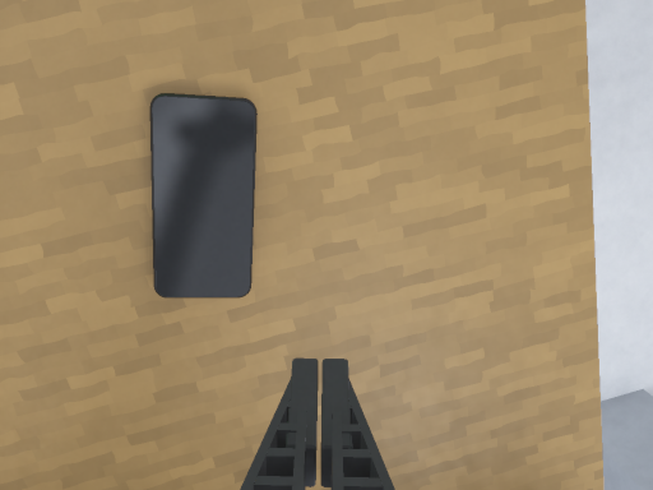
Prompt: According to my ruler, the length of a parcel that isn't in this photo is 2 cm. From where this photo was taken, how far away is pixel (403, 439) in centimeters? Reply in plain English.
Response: It's 52.6 cm away.

